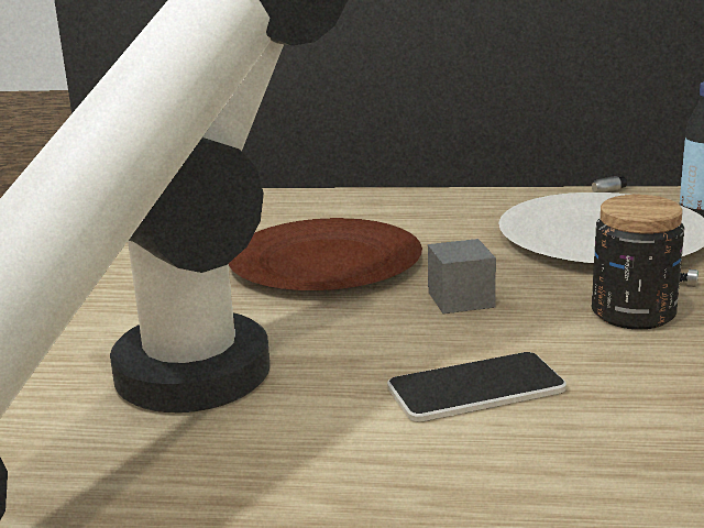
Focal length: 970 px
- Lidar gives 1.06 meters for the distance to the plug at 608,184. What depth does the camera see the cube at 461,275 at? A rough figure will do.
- 0.79 meters
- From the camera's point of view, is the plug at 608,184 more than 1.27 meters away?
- No
